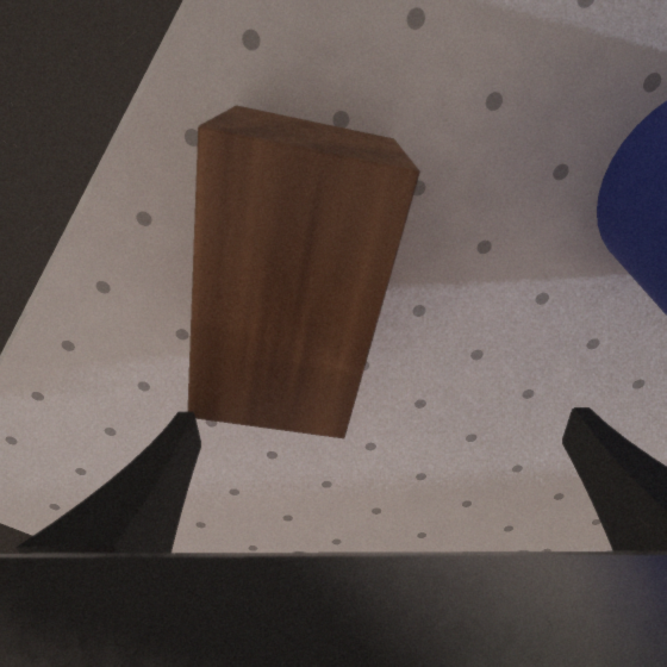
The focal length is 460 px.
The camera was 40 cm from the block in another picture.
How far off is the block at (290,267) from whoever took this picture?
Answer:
about 10.2 cm
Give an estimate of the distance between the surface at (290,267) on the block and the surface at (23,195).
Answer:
about 83.5 cm
